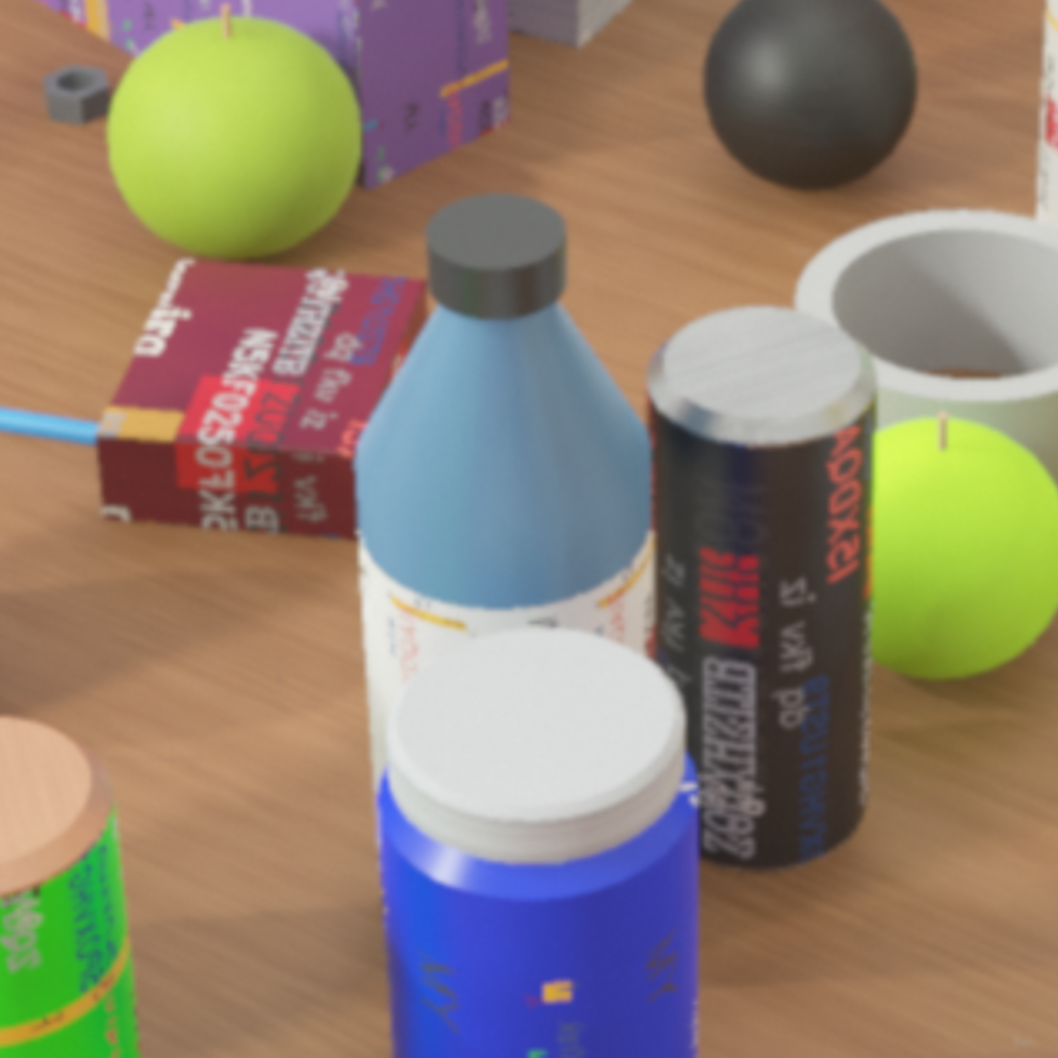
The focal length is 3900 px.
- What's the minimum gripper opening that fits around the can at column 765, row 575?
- Measured across, the can at column 765, row 575 comes to 0.05 m.
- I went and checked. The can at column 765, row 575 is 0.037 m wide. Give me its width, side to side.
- Width-wise, the can at column 765, row 575 comes in at 0.037 m.
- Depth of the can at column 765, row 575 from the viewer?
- In camera coordinates, the can at column 765, row 575 has a depth of 0.654 m.
